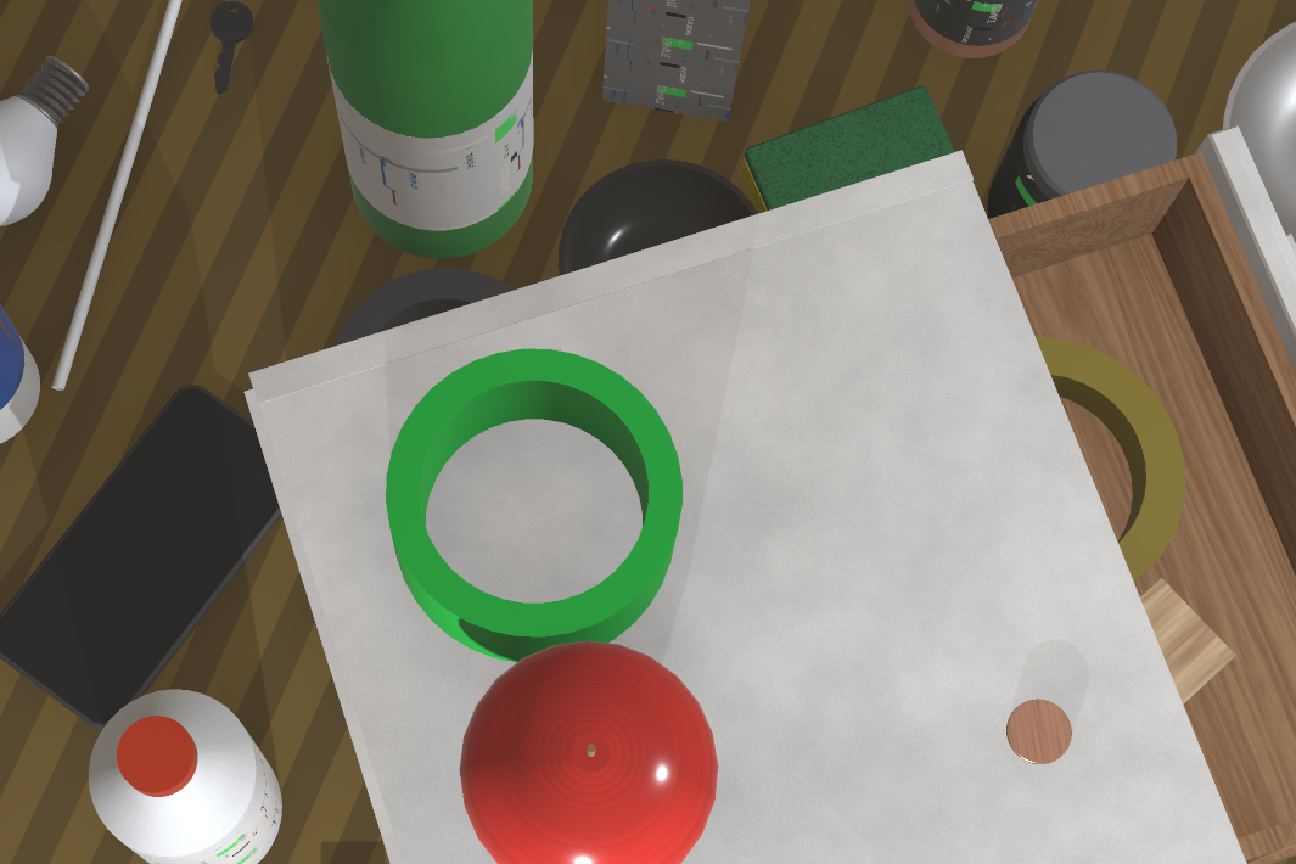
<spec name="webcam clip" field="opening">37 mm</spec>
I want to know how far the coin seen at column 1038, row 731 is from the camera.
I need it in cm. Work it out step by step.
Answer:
Real span ≈ 2.2 cm
Endpoints: (1006, 731), (1071, 731)
Span in the image = 1071 - 1006 = 65 px
Focal length ≈ 2640 px
Distance = focal length * real span / span in the image = 2640 * 2.2 / 65 = 89.4 cm
